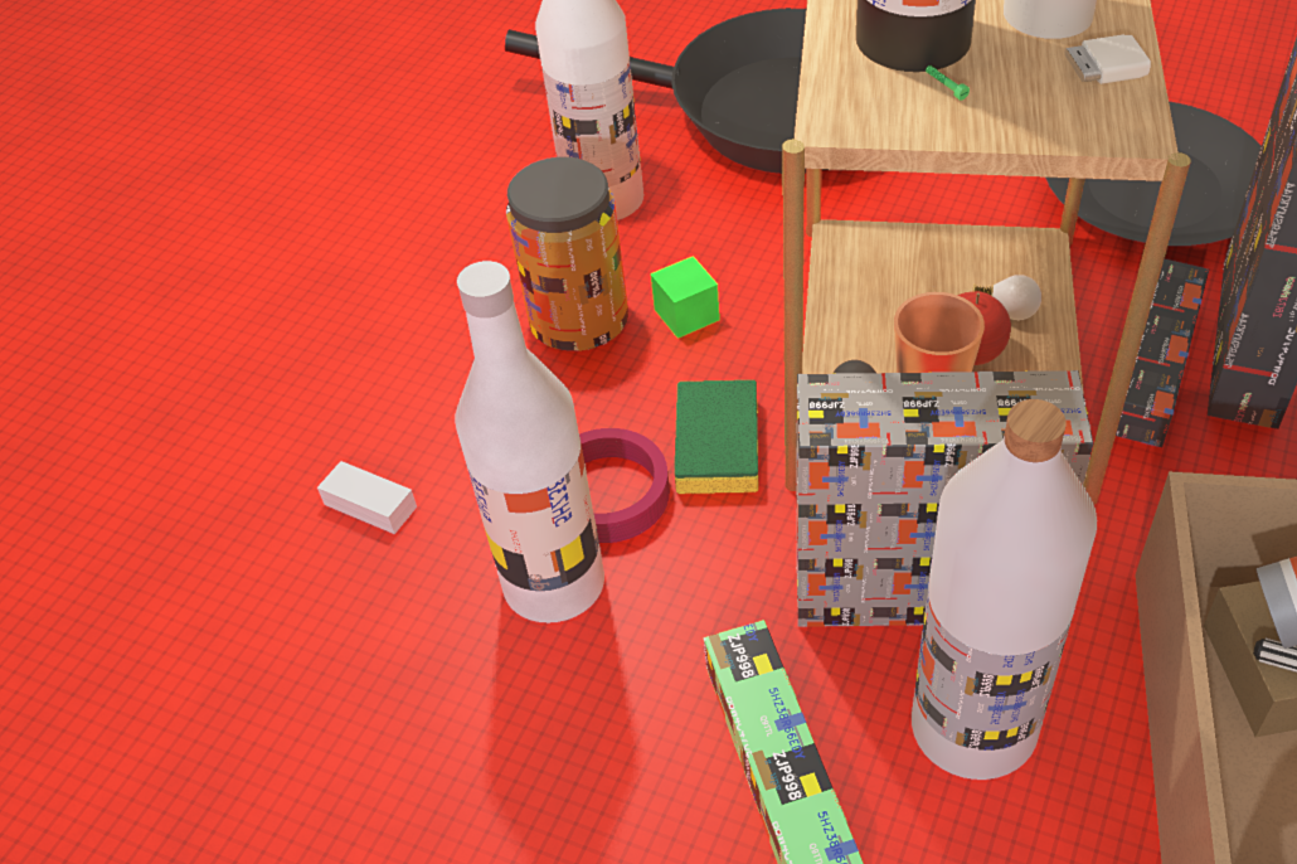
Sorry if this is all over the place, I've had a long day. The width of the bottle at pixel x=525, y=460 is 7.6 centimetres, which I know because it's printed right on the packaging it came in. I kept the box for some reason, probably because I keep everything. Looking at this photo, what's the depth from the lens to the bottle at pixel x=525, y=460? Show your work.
Actual size = 7.6 cm (from the question)
Edges: (465, 456), (577, 425)
Size in the image = sqrt((577 - 465)^2 + (456 - 425)^2) = 116 px
Focal length: about 1380 px
Distance from the camera = focal length * actual size / size in the image = 1380 * 7.6 / 116 = 90.4 cm
